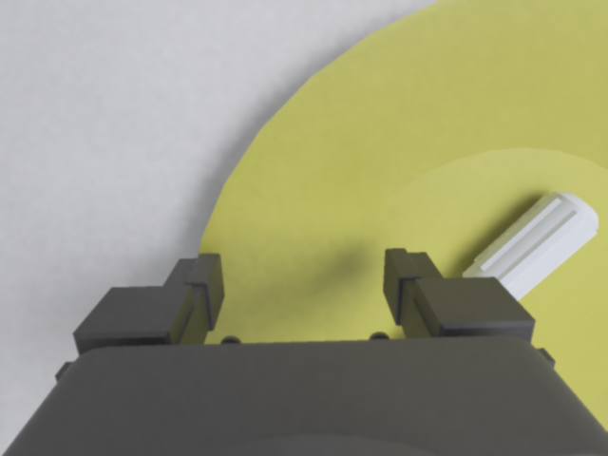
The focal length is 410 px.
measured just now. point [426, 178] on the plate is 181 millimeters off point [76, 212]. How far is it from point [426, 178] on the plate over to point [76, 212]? 181 millimeters
